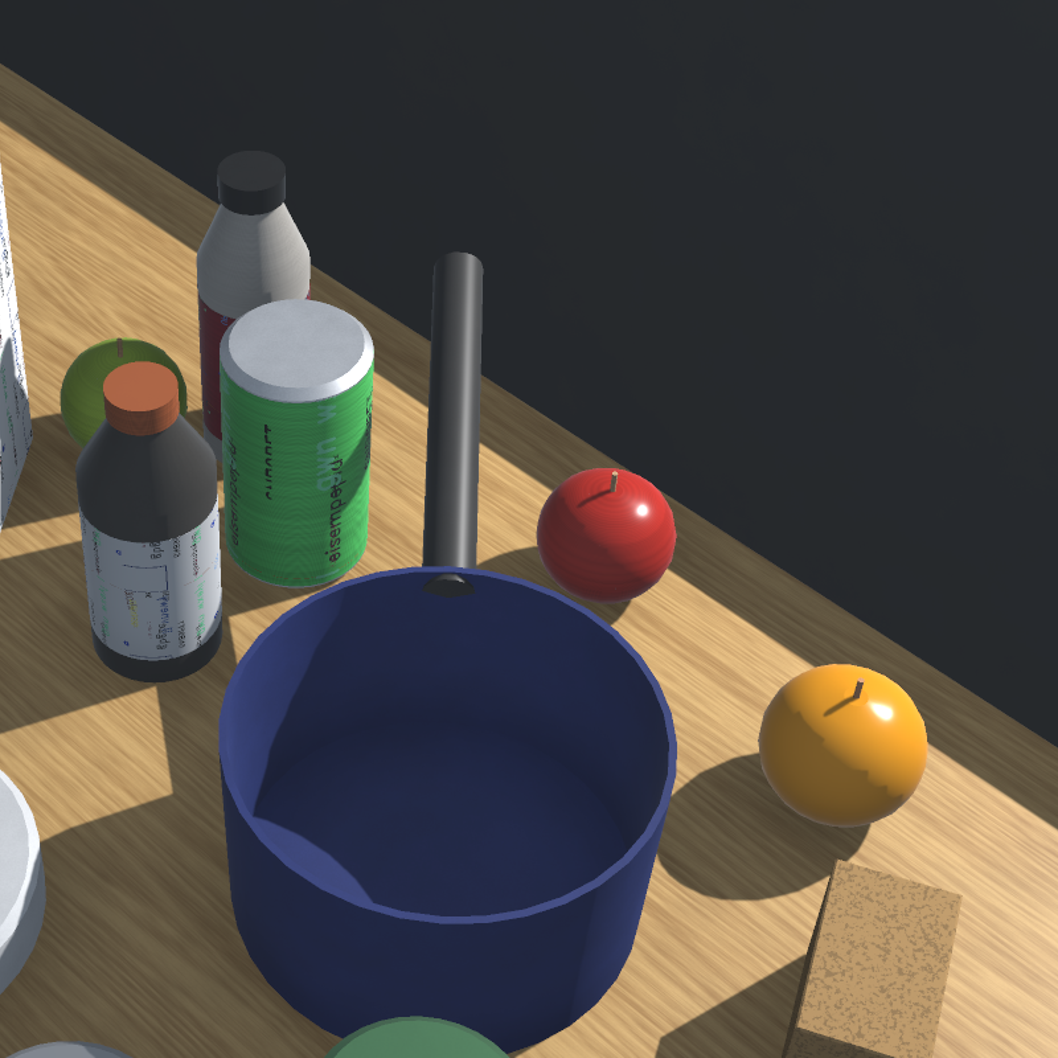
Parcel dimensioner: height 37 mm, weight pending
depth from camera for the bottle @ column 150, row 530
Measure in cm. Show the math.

True span ≈ 5.6 cm
Opposite edges: (81, 525), (217, 518)
Apparent span = √((217 - 81)² + (525 - 518)²) = 136 px
Focal length ≈ 2140 px
Depth = focal length × true span / apparent span = 2140 × 5.6 / 136 = 88.1 cm
